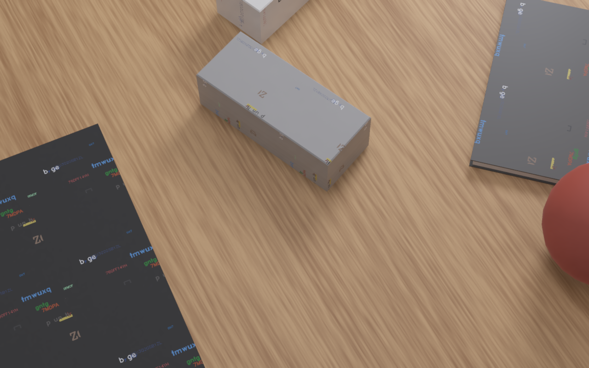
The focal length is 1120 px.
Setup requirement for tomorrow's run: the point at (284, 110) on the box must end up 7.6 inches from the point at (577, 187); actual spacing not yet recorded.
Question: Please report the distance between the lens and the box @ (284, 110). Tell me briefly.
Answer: The depth of the box @ (284, 110) is 29.6 inches.

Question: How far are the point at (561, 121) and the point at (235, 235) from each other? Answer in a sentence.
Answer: From the point at (561, 121) to the point at (235, 235) it is 9.5 inches.

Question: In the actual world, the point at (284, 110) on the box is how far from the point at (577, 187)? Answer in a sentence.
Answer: Between the point at (284, 110) on the box and the point at (577, 187), the distance is 7.8 inches.

